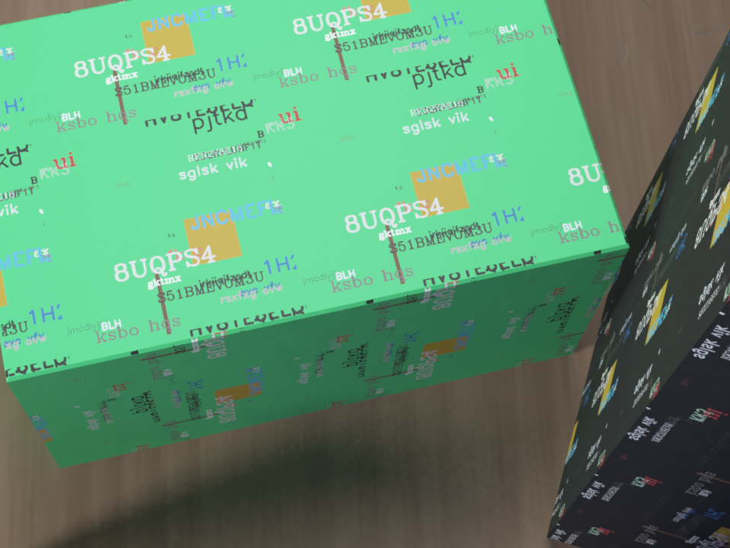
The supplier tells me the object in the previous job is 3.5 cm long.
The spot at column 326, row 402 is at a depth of 41.4 cm.
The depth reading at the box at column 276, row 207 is 35.5 cm.
